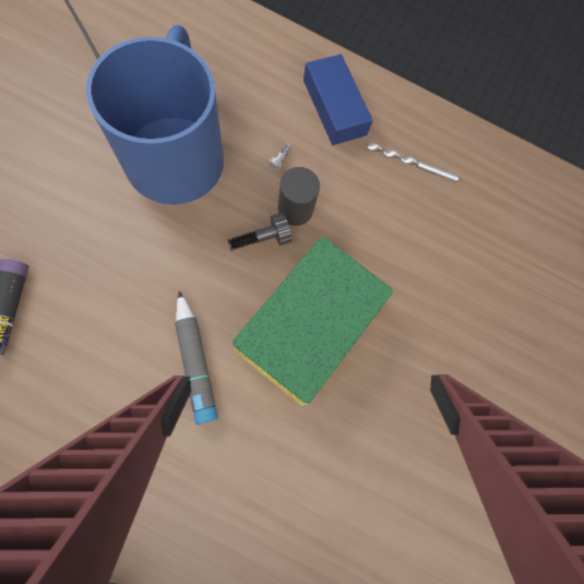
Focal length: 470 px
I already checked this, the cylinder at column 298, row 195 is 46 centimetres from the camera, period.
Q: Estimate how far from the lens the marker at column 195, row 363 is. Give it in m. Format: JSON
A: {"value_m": 0.447}
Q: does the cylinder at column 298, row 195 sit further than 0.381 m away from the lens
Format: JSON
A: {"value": true}
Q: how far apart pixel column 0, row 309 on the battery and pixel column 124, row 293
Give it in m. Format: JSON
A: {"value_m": 0.106}
